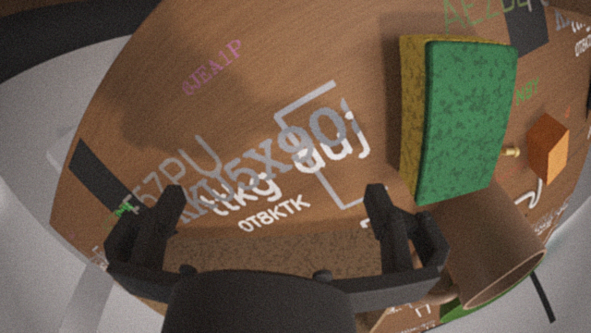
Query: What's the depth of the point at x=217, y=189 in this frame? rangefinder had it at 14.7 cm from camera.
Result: 14.7 cm.
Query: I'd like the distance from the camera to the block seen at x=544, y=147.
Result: 9.8 cm.
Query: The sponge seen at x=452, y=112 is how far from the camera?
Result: 8 cm.
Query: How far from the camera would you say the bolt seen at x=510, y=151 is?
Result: 12 cm.
